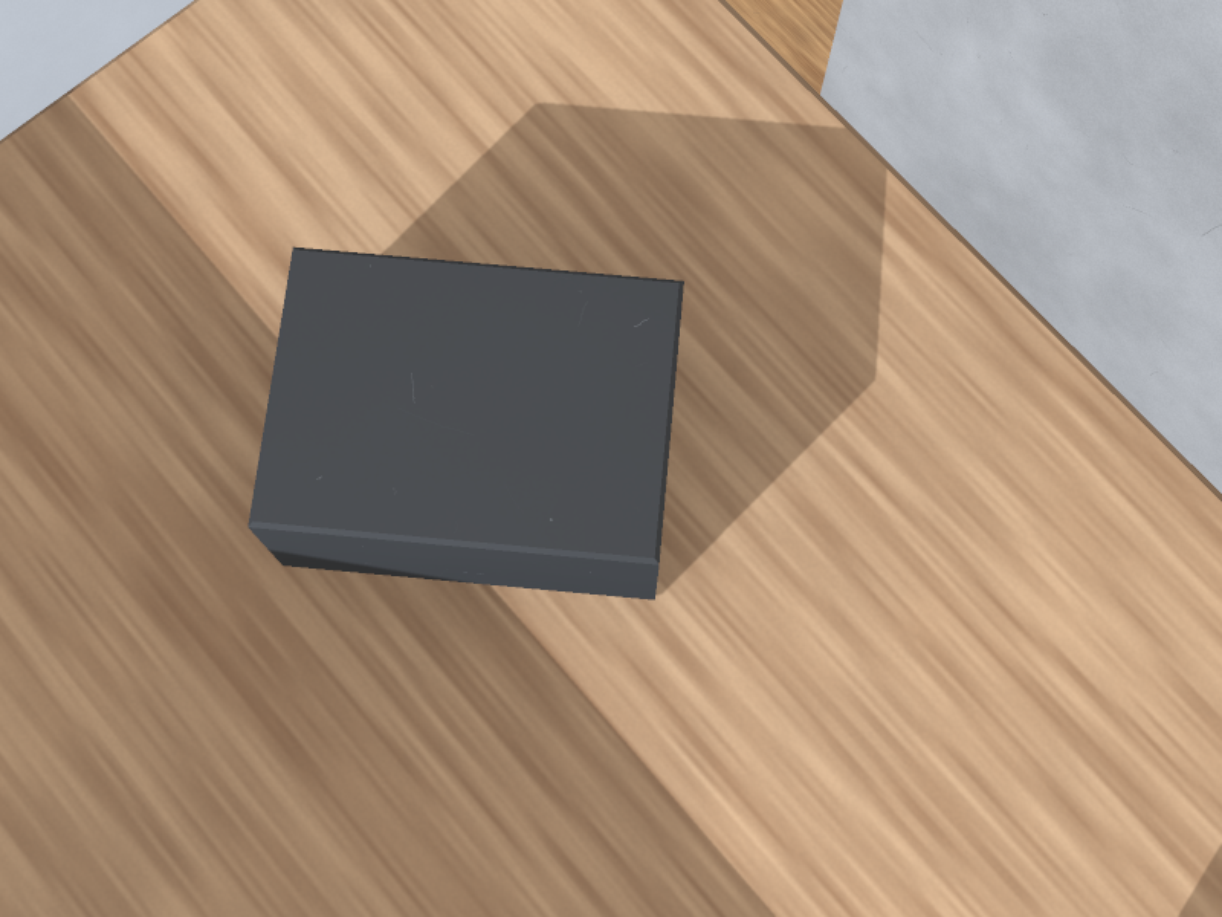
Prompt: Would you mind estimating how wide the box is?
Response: approximately 0.063 metres

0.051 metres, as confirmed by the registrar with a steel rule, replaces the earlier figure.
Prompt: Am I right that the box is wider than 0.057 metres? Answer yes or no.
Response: no

